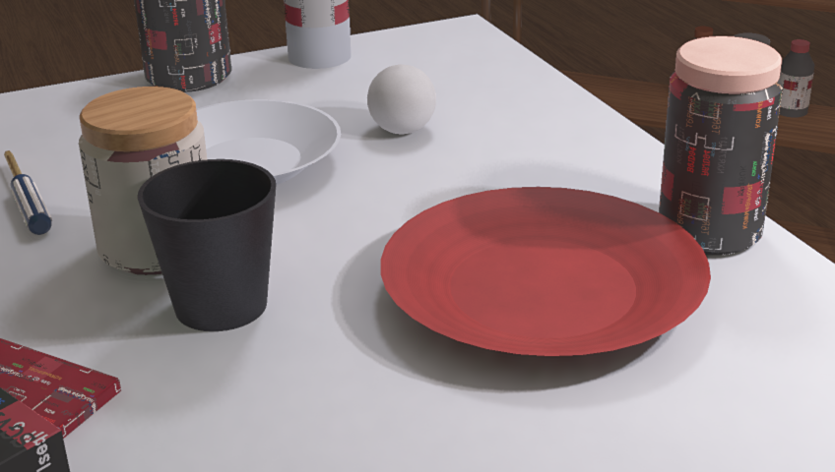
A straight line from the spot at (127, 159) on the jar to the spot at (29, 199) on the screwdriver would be 15 centimetres long.
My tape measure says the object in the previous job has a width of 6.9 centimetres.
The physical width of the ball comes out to 5 centimetres.
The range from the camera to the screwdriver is 89 centimetres.
